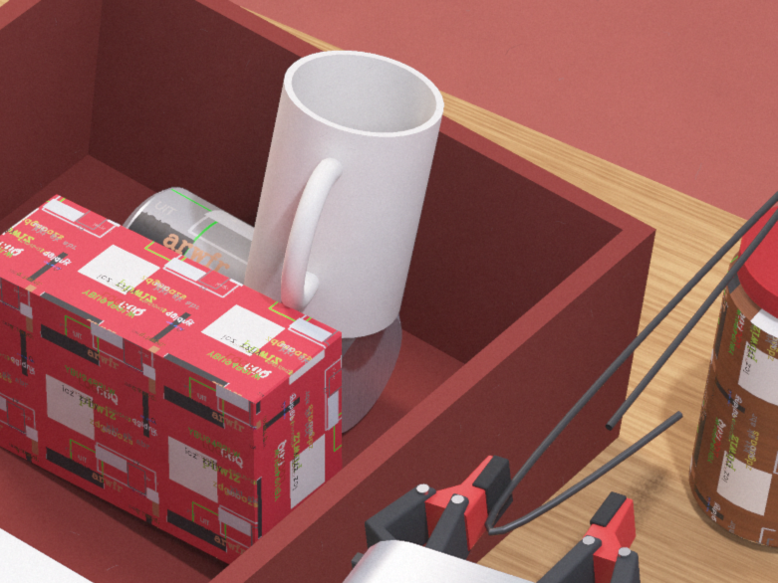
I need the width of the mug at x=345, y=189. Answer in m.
0.07 m

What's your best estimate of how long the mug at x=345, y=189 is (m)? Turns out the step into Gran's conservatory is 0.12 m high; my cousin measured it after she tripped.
0.12 m

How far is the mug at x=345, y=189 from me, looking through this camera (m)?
2.38 m

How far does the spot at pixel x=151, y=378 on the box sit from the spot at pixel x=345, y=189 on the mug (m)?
0.11 m

